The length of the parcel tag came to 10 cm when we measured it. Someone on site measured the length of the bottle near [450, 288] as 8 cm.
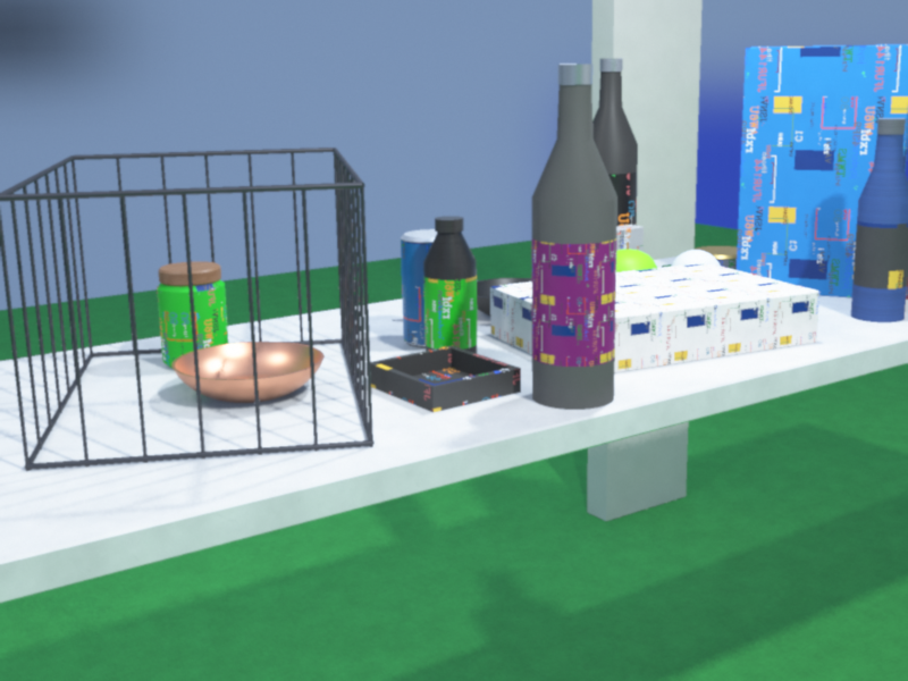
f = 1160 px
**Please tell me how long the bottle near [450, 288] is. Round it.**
8 cm

